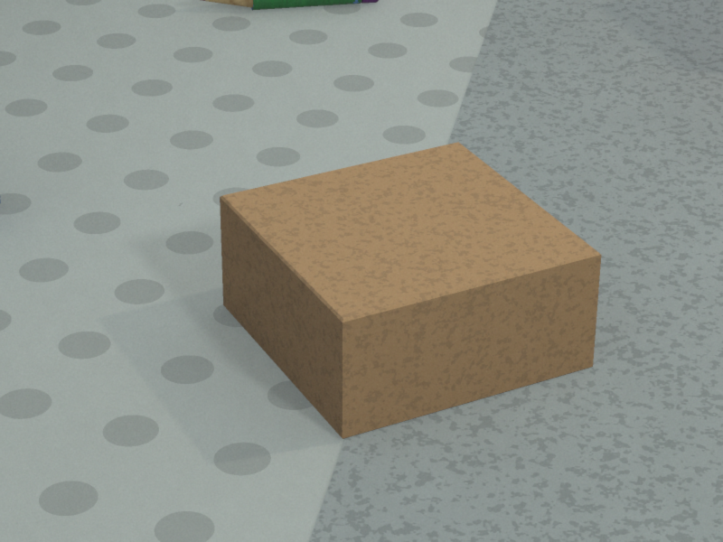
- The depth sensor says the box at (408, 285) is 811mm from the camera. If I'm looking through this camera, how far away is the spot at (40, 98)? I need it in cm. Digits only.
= 110.9
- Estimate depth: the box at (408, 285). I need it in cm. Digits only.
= 81.1
